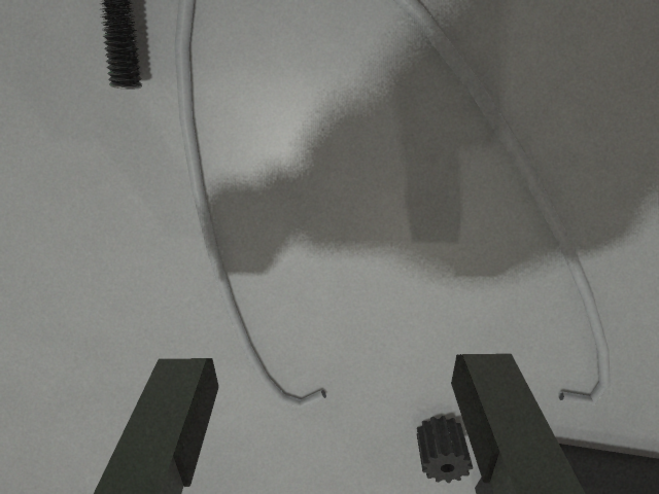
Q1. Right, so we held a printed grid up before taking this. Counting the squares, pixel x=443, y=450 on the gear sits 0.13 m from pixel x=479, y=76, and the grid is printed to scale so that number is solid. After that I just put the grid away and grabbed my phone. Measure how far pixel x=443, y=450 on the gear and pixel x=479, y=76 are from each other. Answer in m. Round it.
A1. 0.13 m.

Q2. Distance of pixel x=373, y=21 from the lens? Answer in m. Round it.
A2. Approximately 0.1 m.

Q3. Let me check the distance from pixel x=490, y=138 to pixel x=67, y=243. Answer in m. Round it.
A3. Approximately 0.13 m.

